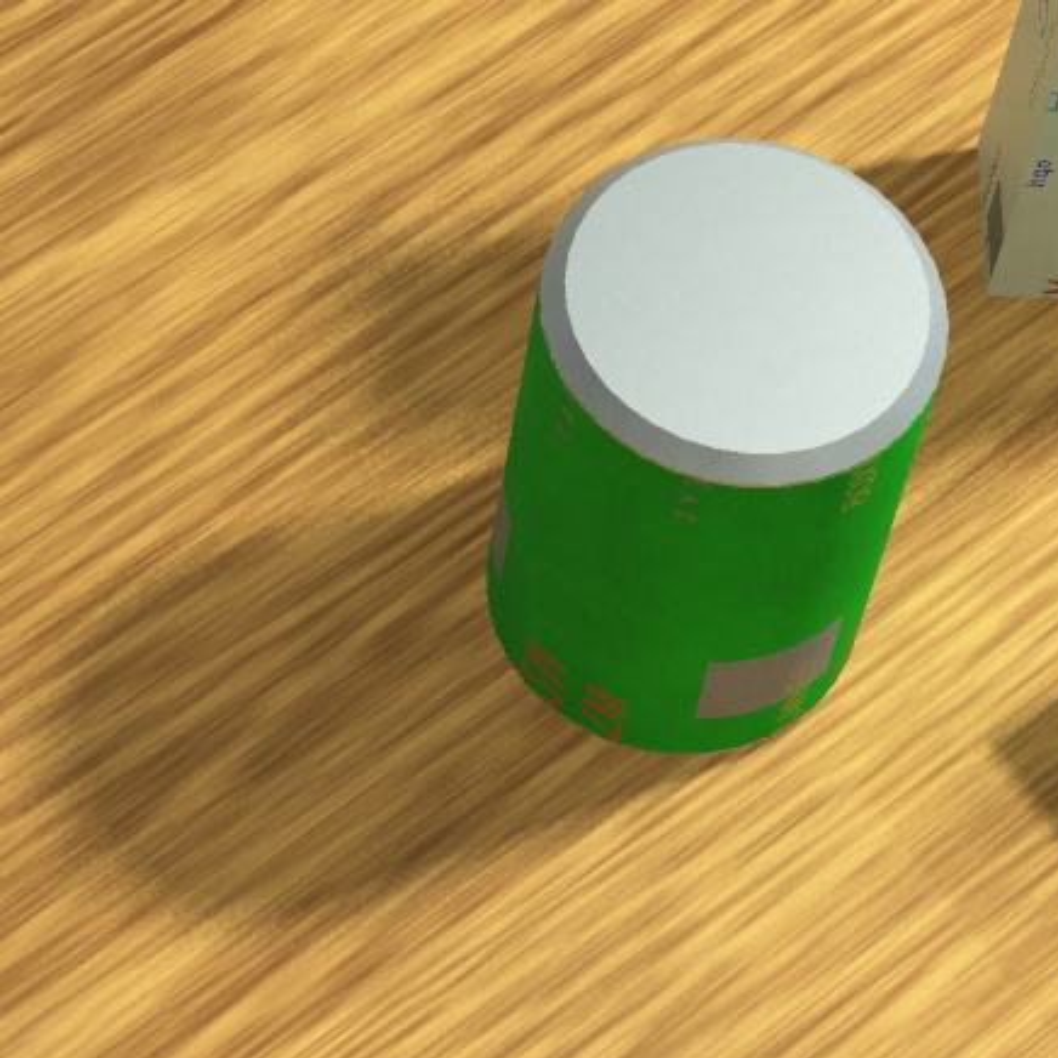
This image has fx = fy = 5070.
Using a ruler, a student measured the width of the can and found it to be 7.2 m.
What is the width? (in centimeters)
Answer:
Roughly 7.2 centimeters. The 7.2 m figure must have the wrong number or unit.
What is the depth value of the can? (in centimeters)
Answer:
The camera is 88.9 centimeters from the can.
